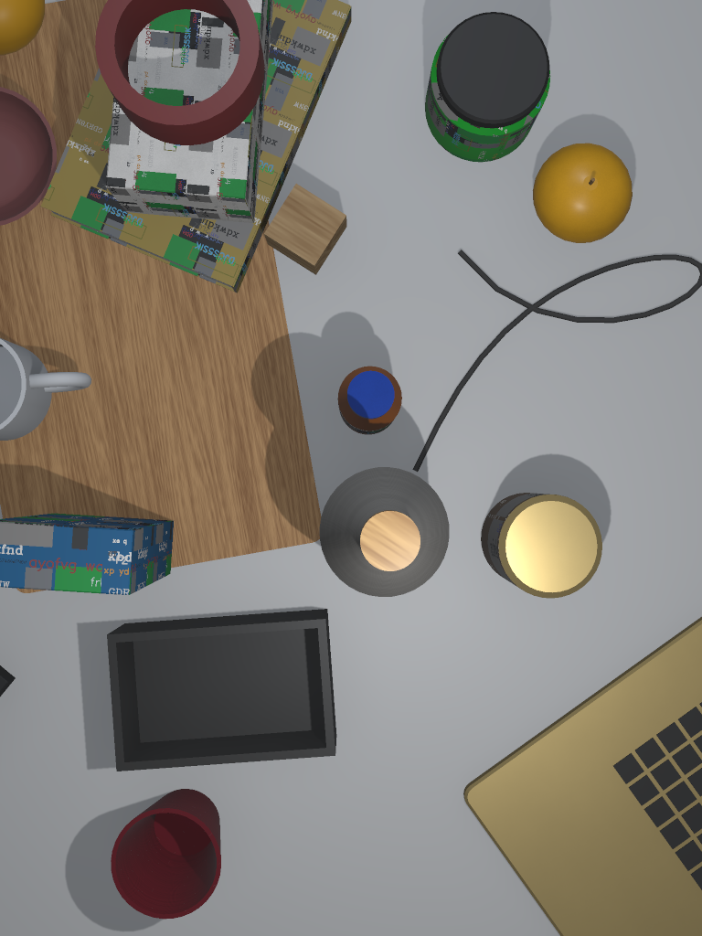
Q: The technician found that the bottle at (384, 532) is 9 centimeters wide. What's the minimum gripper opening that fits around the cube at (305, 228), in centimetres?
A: 5.6
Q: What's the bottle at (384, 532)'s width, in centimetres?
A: 9
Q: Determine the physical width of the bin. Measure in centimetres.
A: 12
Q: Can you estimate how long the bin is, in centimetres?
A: 17.9
